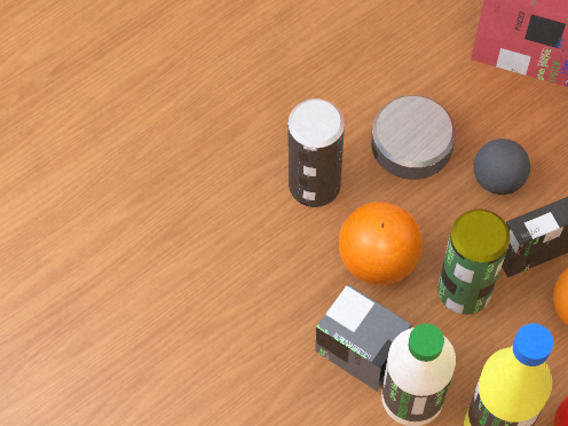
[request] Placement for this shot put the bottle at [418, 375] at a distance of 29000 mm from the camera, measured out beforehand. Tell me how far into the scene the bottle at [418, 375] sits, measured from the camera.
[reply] 29000 mm can't be right. It looks like about 1174 mm.
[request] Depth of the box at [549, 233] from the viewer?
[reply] 1279 mm.
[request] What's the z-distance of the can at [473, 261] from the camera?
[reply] 1211 mm.
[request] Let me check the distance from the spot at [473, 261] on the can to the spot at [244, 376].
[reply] 252 mm.
